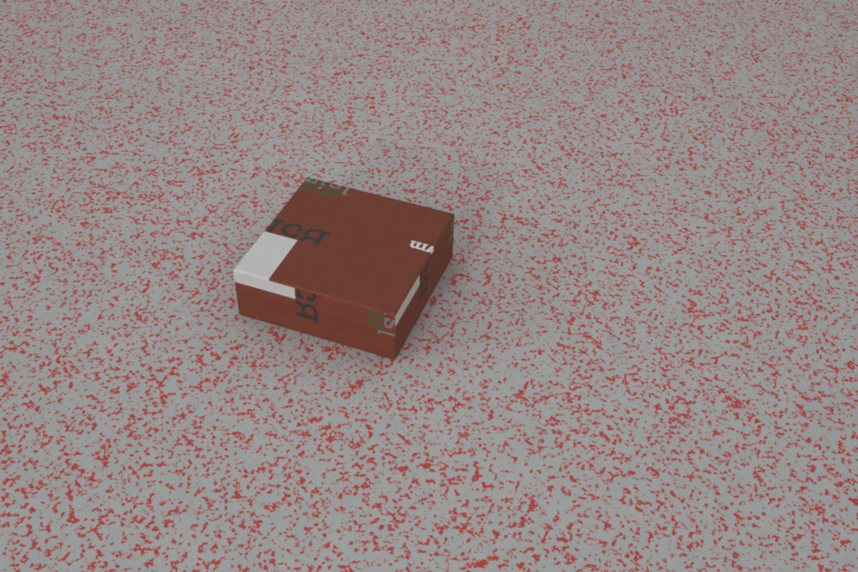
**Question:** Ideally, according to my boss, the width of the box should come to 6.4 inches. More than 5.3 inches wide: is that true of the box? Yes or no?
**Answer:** No

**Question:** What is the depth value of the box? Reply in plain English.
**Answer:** It's 18.2 inches away.

